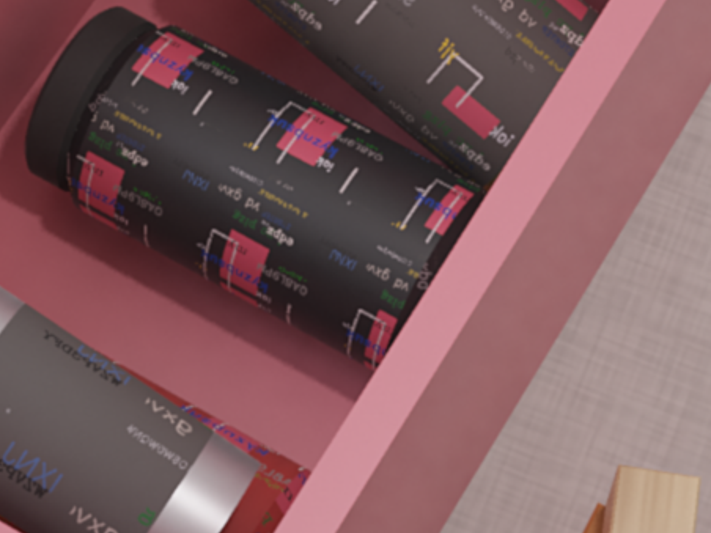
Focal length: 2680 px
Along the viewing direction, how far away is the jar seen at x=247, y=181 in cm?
78.5 centimeters
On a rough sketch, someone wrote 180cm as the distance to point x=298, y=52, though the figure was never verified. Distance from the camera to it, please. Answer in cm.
87.3 centimeters
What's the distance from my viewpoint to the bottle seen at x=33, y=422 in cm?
68.7 centimeters
